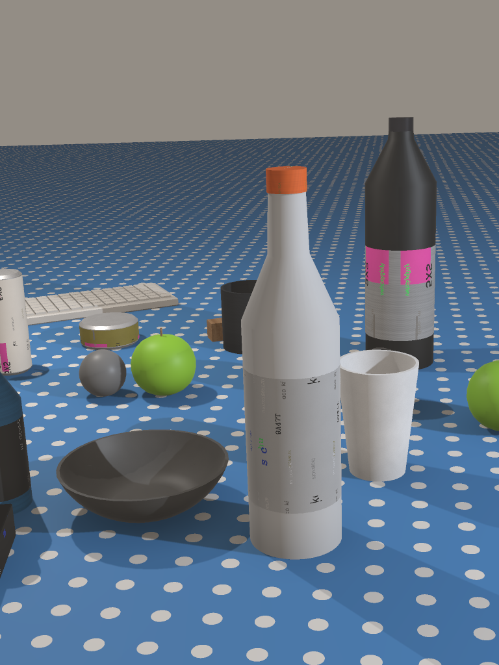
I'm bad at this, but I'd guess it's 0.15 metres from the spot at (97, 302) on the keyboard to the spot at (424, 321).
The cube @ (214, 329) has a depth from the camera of 1.29 metres.
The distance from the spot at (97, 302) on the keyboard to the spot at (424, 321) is 0.587 metres.
